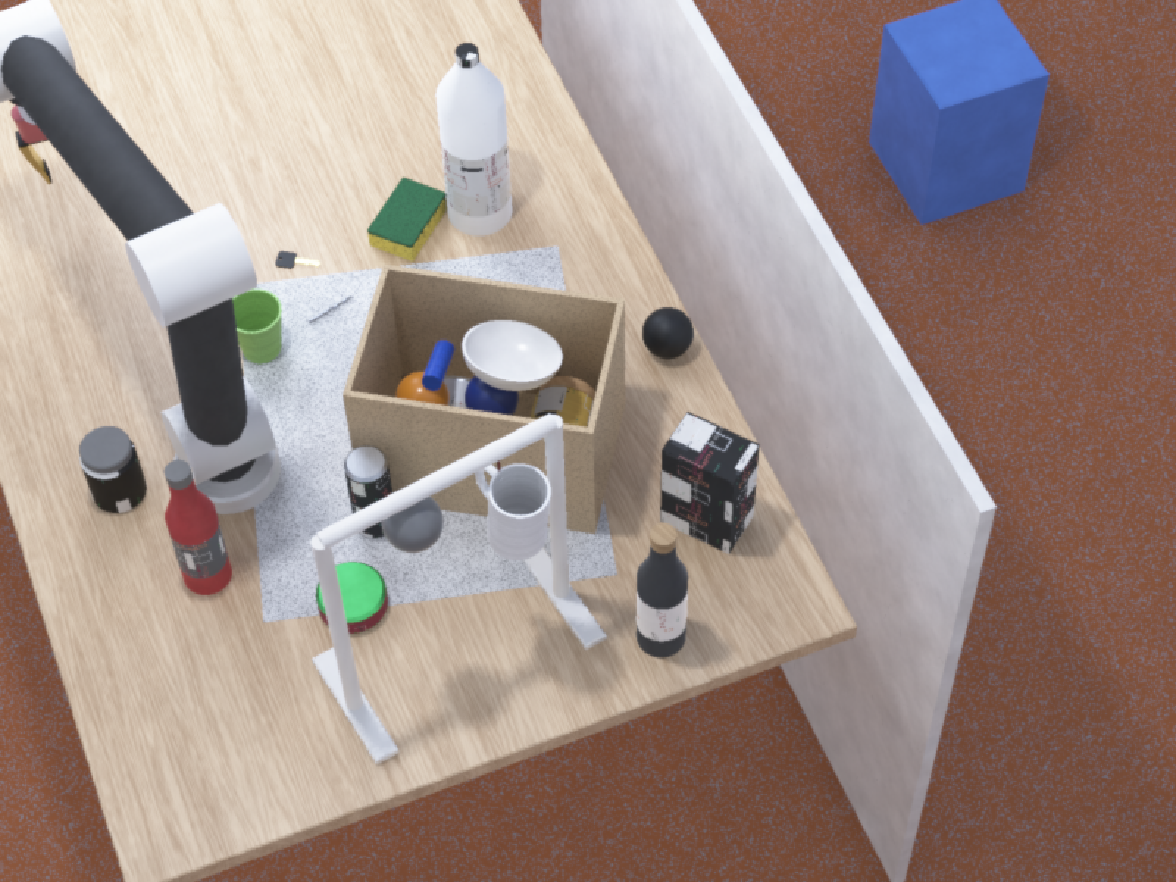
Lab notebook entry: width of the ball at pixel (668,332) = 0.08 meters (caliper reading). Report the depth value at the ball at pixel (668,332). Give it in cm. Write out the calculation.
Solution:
Actual span ≈ 8.0 cm (from the question)
Edge pixels: (643, 332), (693, 332)
Apparent span = 693 − 643 = 50 px
Focal length ≈ 2300 px
Distance = focal length × actual span ÷ apparent span = 2300 × 8.0 ÷ 50 = 368.0 cm
